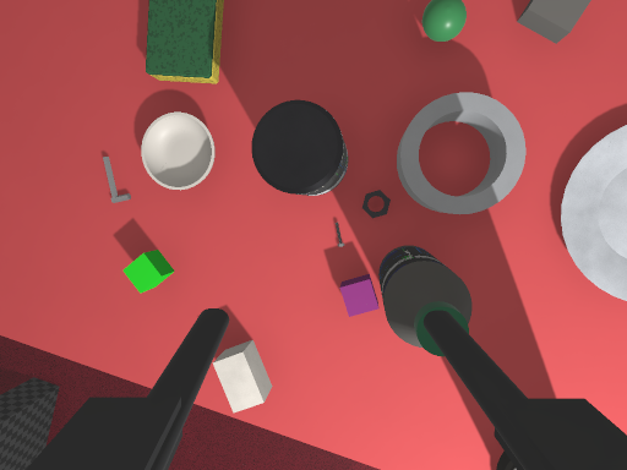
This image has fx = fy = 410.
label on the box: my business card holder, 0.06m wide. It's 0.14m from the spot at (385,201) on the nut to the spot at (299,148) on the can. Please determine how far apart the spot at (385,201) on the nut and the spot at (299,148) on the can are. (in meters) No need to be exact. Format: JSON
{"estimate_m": 0.14}
